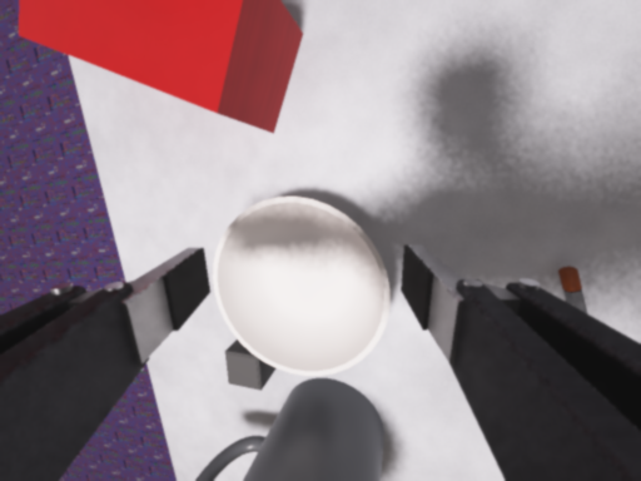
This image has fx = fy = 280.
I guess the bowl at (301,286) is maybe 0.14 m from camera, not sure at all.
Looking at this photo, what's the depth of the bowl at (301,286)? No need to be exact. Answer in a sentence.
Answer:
Along the camera's viewing axis, the bowl at (301,286) is 0.19 m out.
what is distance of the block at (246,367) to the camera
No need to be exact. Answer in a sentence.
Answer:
The distance from the camera to the block at (246,367) is 0.19 m.
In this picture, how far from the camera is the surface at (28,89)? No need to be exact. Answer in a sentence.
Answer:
The depth at the surface at (28,89) is 1.24 m.
